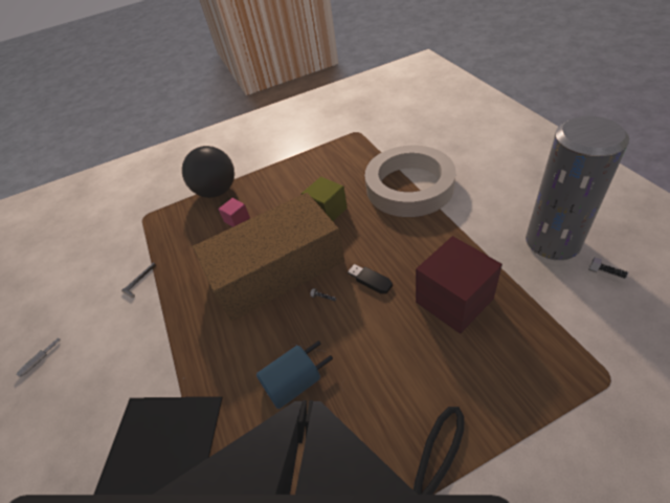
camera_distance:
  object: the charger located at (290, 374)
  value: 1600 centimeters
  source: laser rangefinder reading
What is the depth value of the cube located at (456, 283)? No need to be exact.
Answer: 36 centimeters
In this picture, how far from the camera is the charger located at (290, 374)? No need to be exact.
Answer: 1600 centimeters can't be right. It looks like about 35 centimeters.
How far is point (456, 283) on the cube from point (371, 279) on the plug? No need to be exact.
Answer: 10 centimeters
